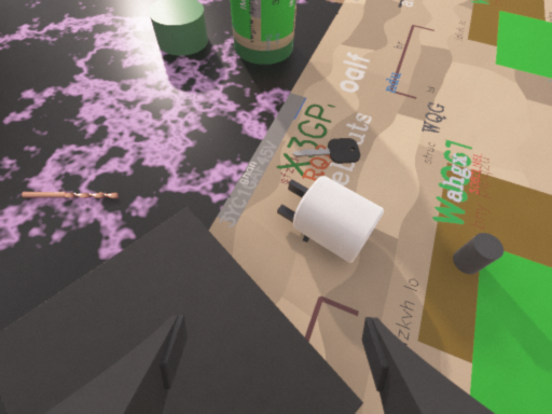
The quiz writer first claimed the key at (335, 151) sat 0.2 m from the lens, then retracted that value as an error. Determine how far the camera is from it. 0.269 m.
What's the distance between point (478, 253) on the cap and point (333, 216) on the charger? 0.092 m.
